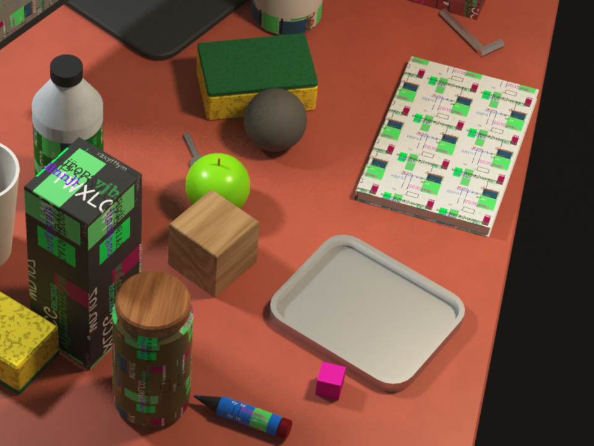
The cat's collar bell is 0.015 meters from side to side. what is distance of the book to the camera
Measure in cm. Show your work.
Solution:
True span ≈ 13.5 cm
Edges: (384, 122), (512, 167)
Span in pixels = sqrt((512 - 384)^2 + (167 - 122)^2) = 136 px
Focal length ≈ 2160 px
Distance from the camera = focal length * true span / span in pixels = 2160 * 13.5 / 136 = 214.4 cm
